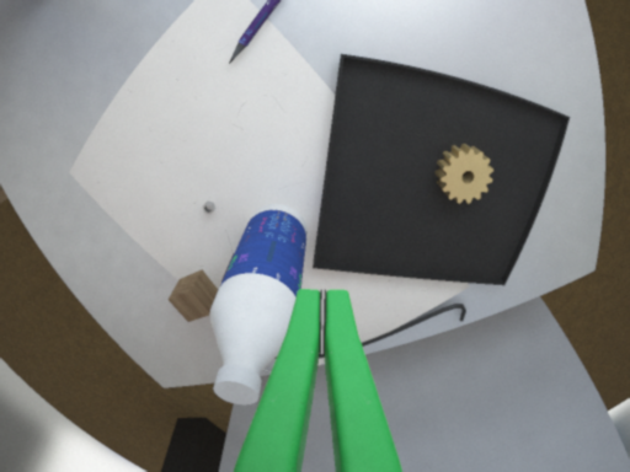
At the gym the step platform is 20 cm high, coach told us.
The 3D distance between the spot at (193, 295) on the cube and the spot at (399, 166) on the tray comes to 28 cm.
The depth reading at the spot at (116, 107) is 29 cm.
